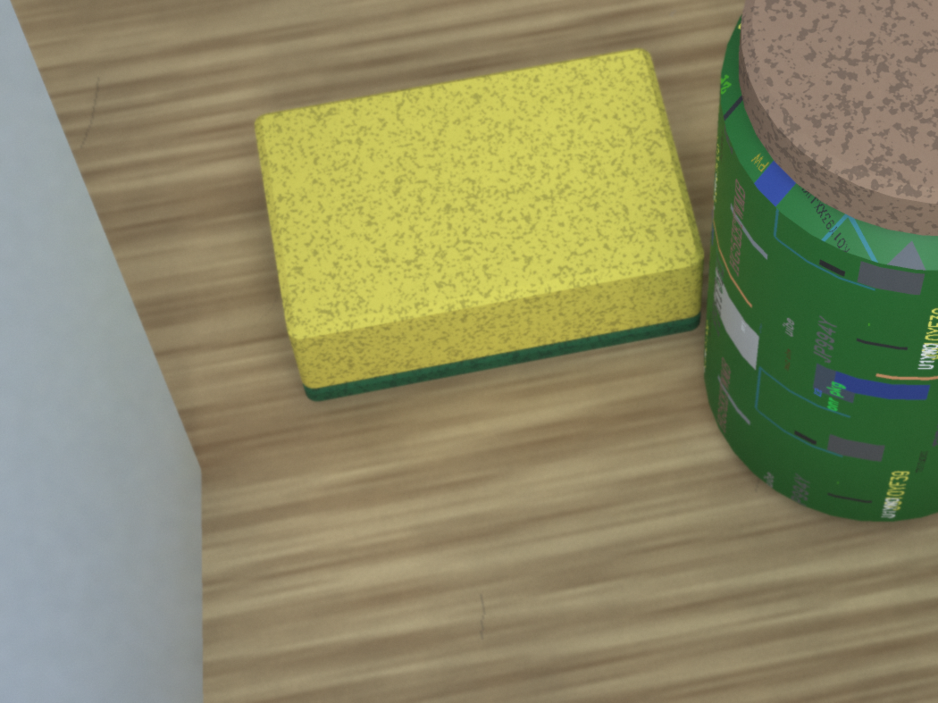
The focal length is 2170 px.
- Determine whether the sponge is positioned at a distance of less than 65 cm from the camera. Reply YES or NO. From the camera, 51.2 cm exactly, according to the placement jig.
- YES
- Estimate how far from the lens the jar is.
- 40.4 cm
